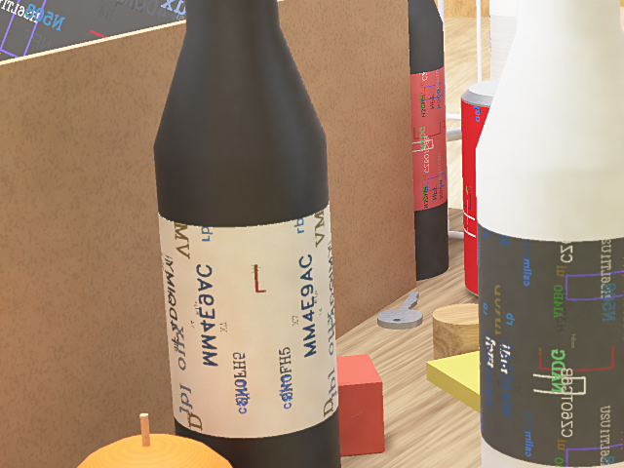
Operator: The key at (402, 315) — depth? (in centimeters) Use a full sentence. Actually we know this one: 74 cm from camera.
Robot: The distance between the lens and the key at (402, 315) is 74 centimetres.
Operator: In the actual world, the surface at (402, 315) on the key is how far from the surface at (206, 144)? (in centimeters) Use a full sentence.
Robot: The direct distance between the surface at (402, 315) on the key and the surface at (206, 144) works out to 28.1 centimetres.
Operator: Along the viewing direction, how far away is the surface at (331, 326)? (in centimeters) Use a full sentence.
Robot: Relative to the camera, the surface at (331, 326) sits at a depth of 51.5 centimetres.
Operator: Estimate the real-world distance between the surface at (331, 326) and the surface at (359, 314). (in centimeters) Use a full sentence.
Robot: Taking depth into account, the surface at (331, 326) and the surface at (359, 314) are 22.5 centimetres apart.
